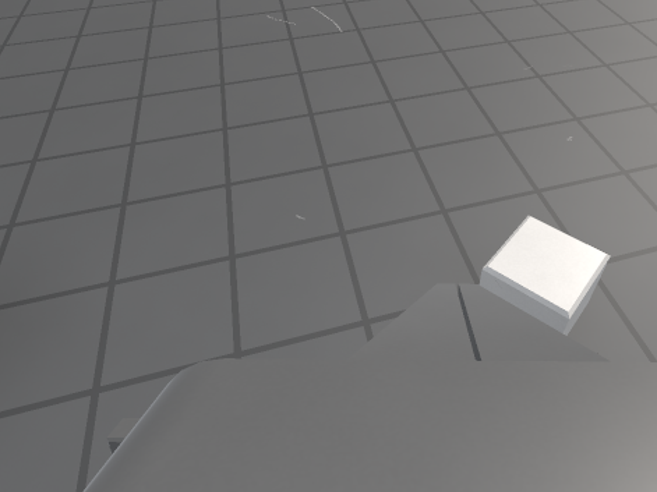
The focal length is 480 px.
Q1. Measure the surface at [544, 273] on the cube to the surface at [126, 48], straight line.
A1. 31.8 cm.

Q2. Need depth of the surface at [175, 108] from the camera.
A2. 29 cm.

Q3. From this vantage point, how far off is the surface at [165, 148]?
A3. 26.6 cm.

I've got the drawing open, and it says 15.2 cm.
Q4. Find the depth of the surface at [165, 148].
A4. 15.2 cm.

